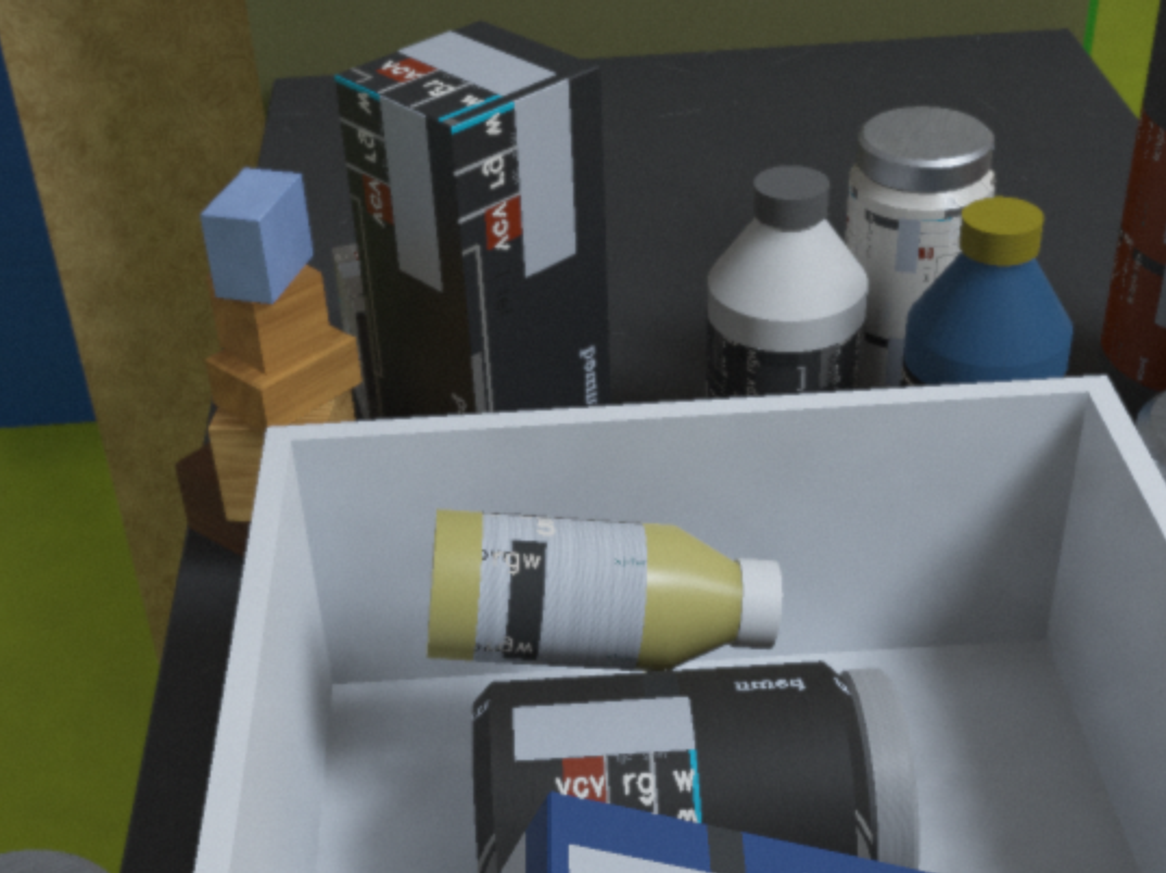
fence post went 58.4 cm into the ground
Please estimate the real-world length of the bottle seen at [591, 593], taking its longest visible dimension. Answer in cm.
11.5
